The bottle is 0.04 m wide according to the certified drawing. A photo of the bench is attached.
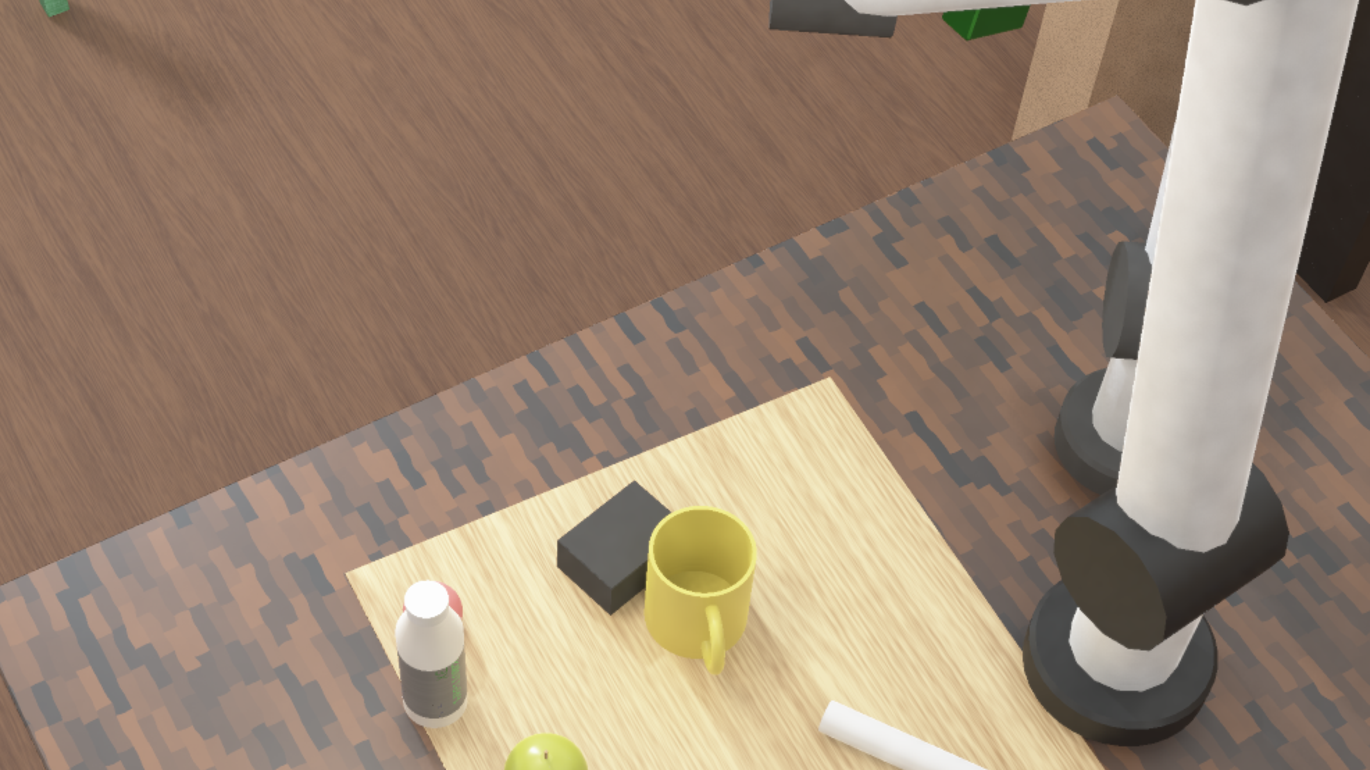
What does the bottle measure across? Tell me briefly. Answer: 0.04 m, going by the figure you gave.
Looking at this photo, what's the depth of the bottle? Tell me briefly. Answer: The depth is 1.27 m.
